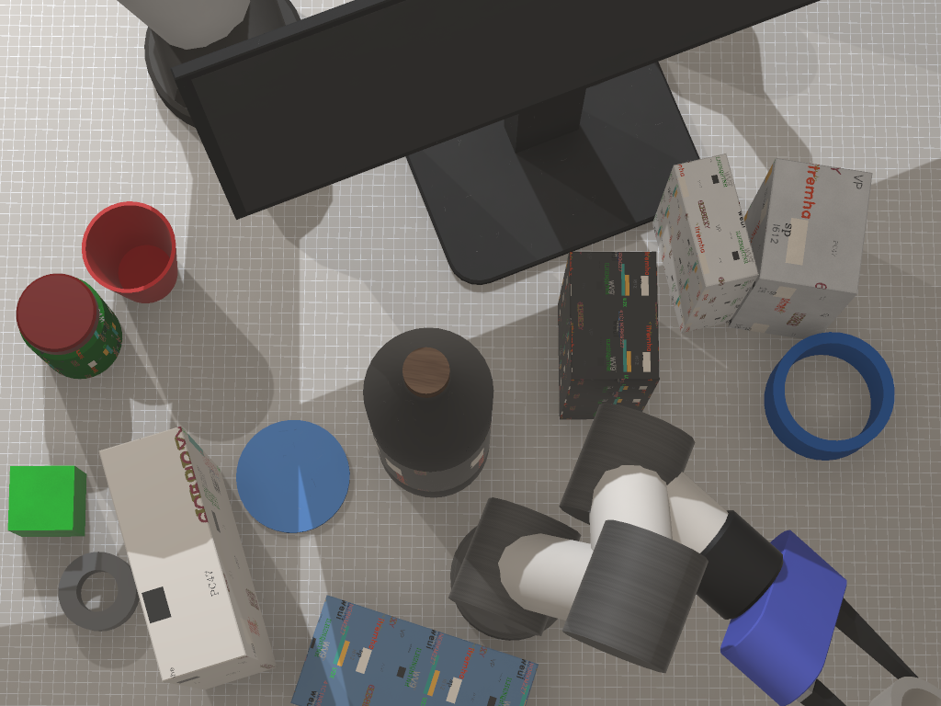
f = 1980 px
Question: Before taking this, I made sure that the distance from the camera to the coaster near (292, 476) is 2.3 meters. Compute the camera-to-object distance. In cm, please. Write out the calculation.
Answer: Depth: about 230.0 cm, as given
Answer: 230.0 cm
